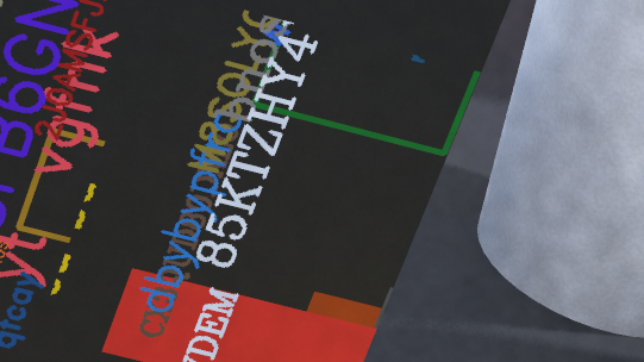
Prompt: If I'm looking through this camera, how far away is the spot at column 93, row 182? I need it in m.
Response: 0.428

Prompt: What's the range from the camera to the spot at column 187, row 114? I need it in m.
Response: 0.424

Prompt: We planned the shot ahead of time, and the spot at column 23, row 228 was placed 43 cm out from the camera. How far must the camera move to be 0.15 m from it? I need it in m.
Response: 0.28

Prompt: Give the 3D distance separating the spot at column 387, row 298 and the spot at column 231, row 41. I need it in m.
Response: 0.037

